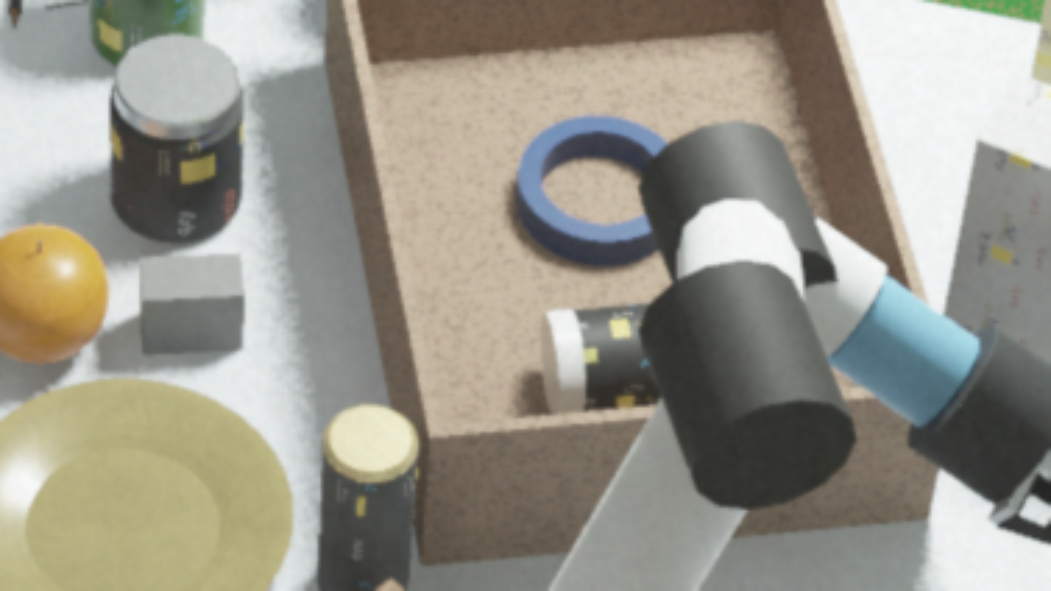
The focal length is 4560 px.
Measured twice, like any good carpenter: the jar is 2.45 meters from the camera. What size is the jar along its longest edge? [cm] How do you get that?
Distance = 245.0 cm (as stated)
Edges: (177, 37), (177, 241)
Size in the image = 241 - 37 = 204 px
Physical size = distance × size in the image / focal length = 245.0 × 204 / 4560 = 11.0 cm
